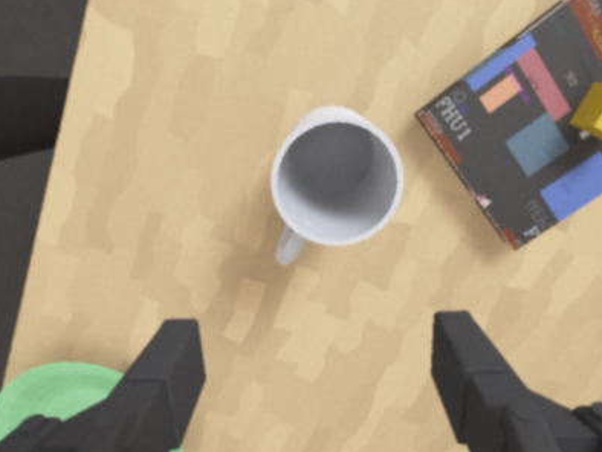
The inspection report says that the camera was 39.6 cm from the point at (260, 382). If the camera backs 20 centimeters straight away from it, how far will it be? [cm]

59.6 centimeters

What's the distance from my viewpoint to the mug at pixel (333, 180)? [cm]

33.1 centimeters

